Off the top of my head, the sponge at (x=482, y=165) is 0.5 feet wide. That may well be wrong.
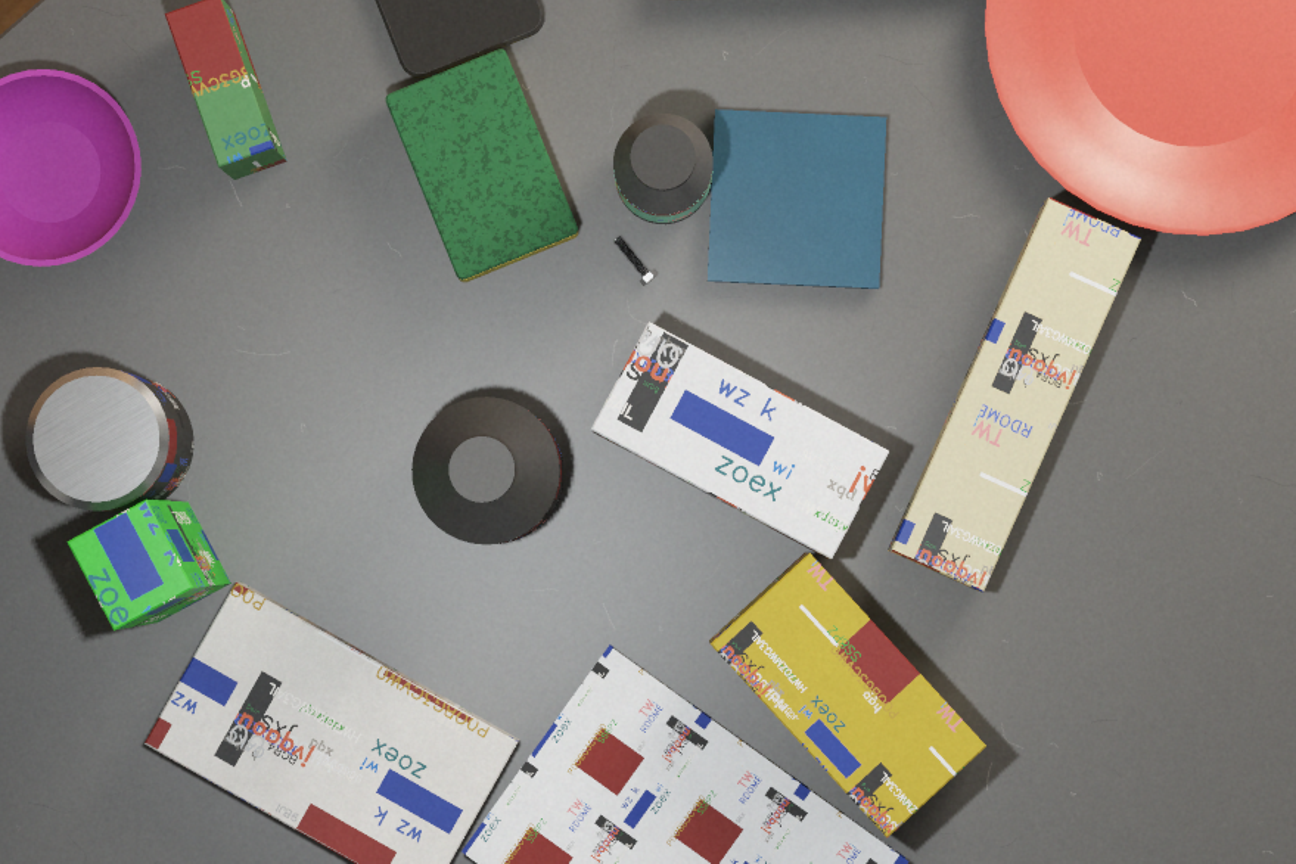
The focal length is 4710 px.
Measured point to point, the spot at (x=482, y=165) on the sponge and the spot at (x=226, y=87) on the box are 0.4 feet apart.
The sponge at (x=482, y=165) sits 7.4 feet from the camera.
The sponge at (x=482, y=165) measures 0.2 feet across.
